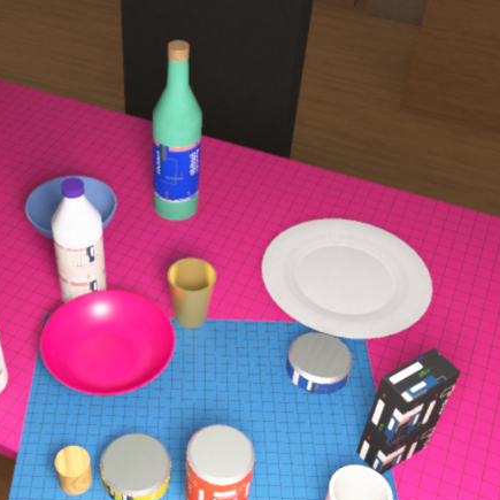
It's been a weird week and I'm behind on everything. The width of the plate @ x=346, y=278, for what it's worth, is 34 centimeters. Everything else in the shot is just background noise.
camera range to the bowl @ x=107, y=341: 142.4 centimeters
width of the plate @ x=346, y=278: 34 centimeters
